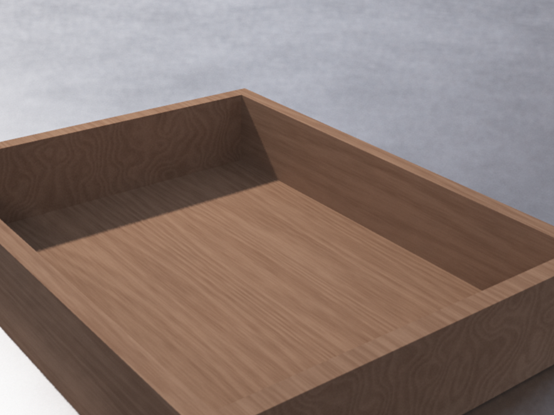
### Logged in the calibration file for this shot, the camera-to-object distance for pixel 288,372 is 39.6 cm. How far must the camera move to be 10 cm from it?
29.6 cm.

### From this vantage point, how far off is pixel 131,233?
~50.9 cm.

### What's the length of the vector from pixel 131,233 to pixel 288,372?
~15.2 cm.

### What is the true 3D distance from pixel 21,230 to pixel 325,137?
~17.6 cm.

